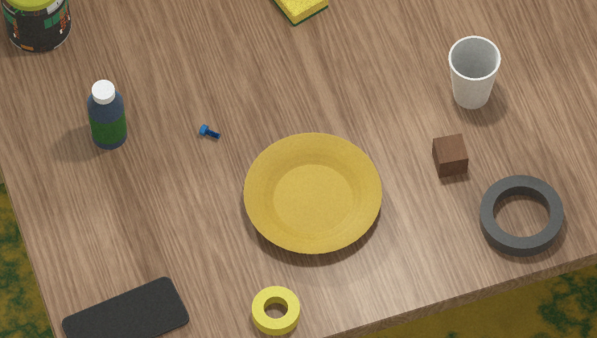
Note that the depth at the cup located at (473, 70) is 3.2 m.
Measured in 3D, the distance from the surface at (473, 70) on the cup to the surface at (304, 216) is 0.28 m.
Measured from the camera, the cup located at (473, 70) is 3.2 m away.
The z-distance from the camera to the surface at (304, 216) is 3.12 m.
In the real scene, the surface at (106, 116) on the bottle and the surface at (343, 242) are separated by 0.31 m, point to point.
